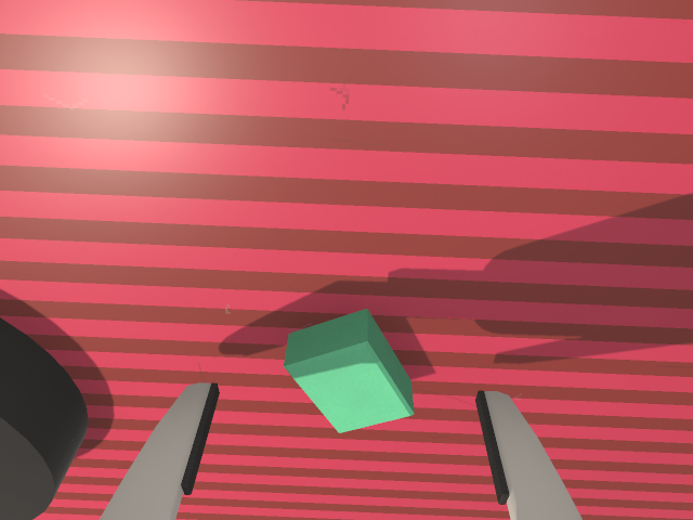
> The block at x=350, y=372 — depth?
The block at x=350, y=372 sits about 13 centimeters away.
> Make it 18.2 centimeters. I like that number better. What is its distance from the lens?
The block at x=350, y=372 sits about 13 centimeters away.
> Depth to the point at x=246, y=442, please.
17.9 centimeters or so.
